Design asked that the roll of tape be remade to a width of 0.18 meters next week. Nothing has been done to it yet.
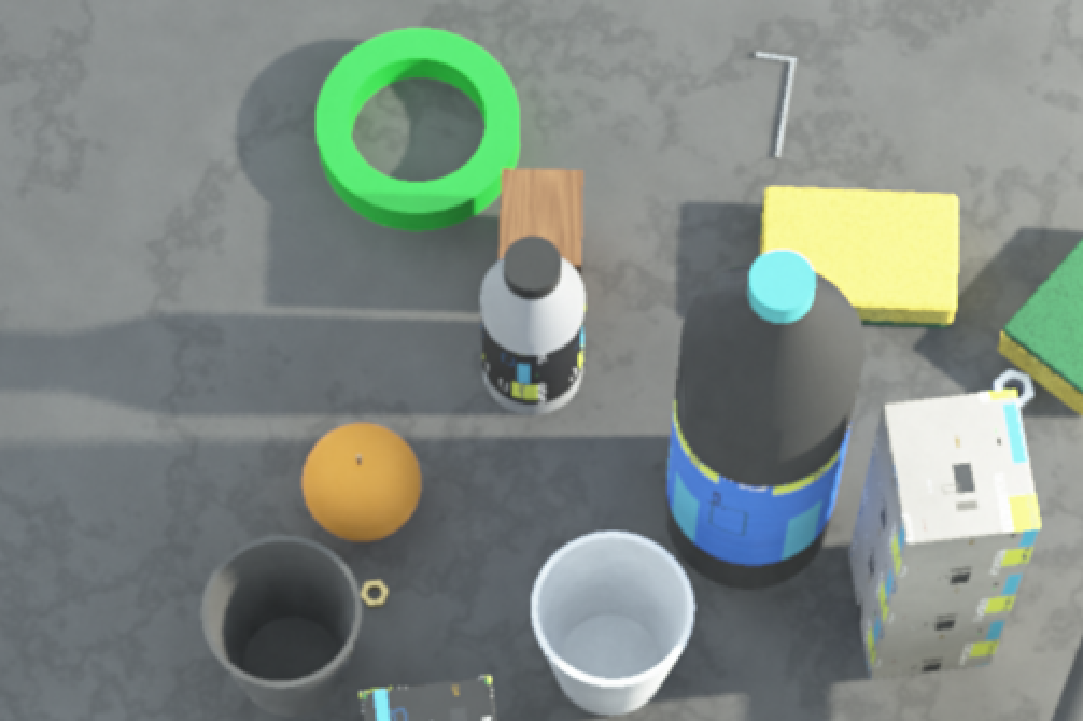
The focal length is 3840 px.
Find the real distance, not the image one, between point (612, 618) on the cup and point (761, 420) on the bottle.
About 0.24 meters, straight-line.
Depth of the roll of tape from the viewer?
2.12 meters from the camera.
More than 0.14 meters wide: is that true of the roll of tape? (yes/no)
no
